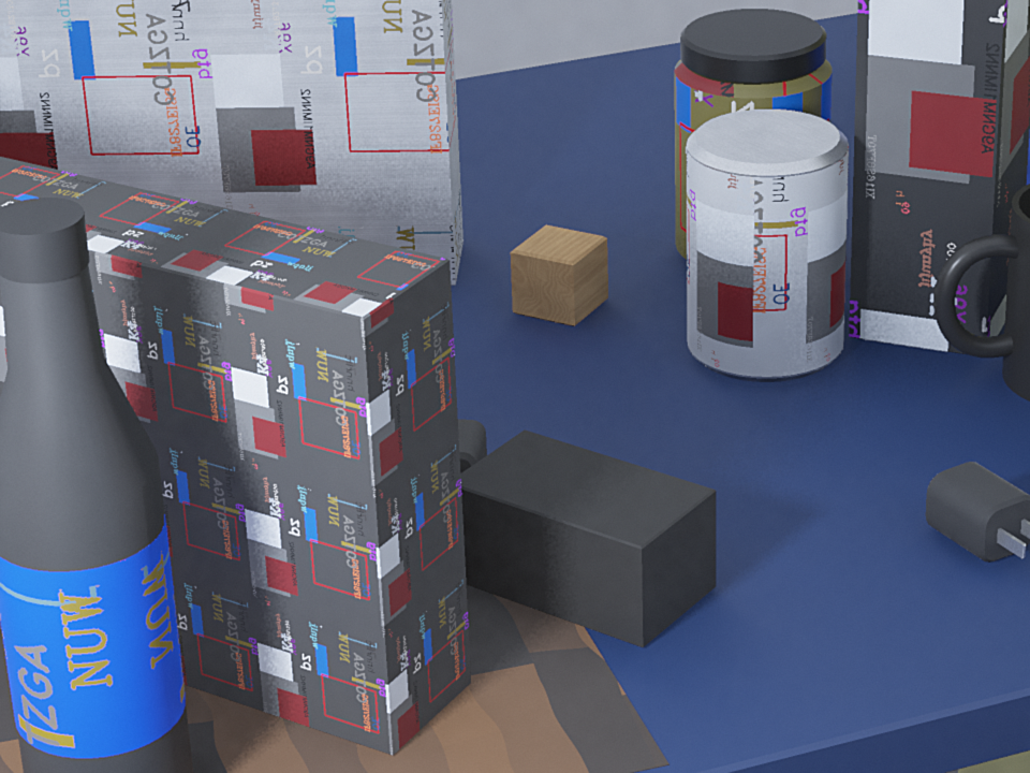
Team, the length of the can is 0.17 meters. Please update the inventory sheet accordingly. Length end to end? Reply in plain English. It's 0.17 meters long.
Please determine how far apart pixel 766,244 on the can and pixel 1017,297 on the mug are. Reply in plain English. Straight line: 0.156 meters.
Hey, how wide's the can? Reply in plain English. 0.098 meters
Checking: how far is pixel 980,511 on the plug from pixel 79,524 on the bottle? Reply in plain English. It comes to 0.521 meters.
